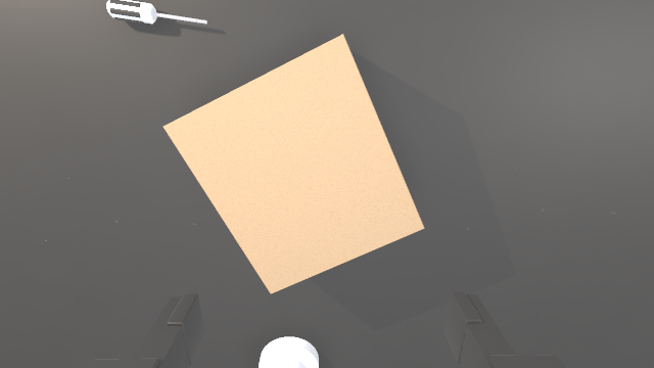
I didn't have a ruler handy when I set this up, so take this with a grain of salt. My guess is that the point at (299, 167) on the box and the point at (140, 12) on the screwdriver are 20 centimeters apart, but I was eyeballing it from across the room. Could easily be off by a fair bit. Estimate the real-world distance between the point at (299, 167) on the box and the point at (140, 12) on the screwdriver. About 22 centimeters
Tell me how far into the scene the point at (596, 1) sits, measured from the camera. About 36 centimeters
